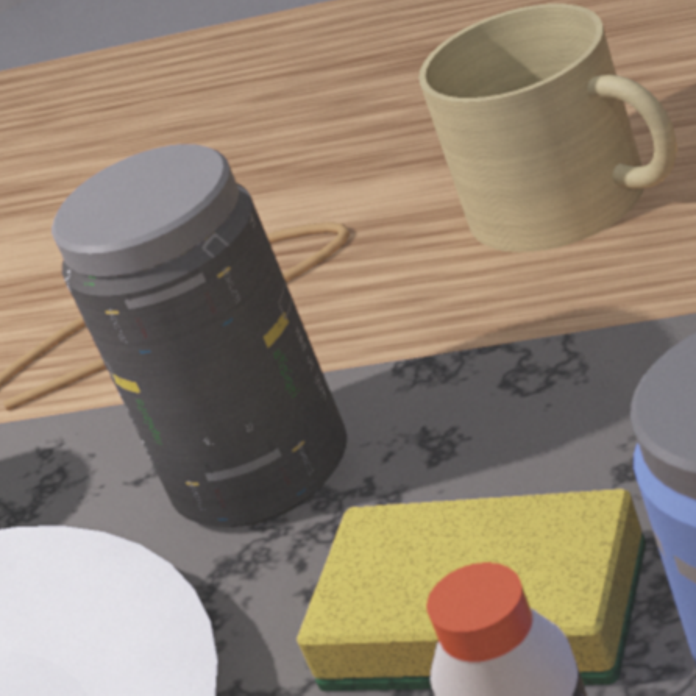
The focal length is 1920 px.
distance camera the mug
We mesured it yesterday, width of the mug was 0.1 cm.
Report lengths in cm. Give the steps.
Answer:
0.1 cm can't be right, so I'll go by the picture.
Physical size ~ 10.1 cm
Edges: (447, 159), (646, 91)
Size in pixels = sqrt((646 - 447)**2 + (159 - 91)**2) = 210 px
Depth = focal length * physical size / size in pixels = 1920 * 10.1 / 210 = 92.3 cm
